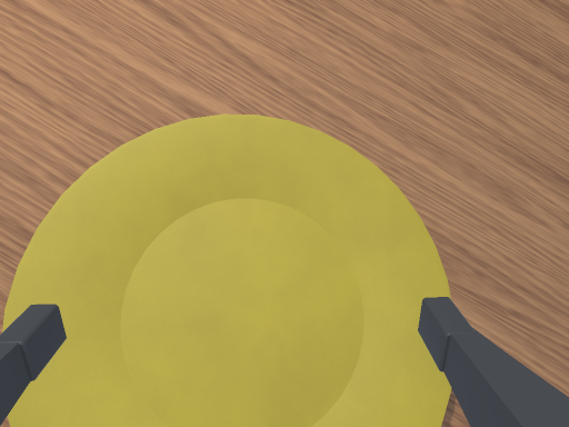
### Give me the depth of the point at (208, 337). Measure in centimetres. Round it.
21 centimetres.

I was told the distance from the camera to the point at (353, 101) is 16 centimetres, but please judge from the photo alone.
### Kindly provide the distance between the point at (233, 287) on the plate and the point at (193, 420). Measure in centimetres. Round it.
7 centimetres.

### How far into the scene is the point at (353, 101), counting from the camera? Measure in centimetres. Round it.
27 centimetres.

